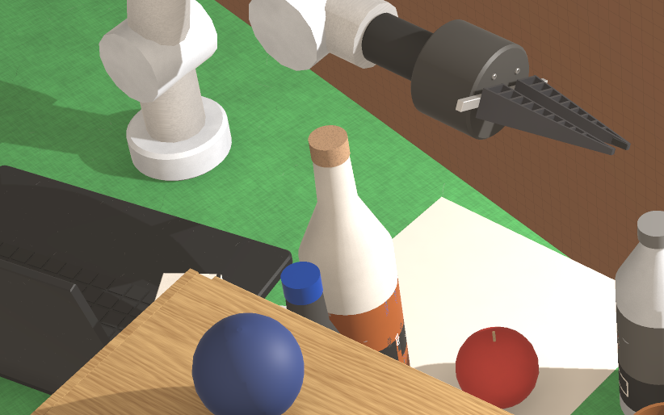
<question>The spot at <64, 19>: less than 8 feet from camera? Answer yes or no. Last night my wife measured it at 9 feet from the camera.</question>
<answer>no</answer>
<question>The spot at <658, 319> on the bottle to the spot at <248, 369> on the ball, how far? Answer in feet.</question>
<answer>2</answer>
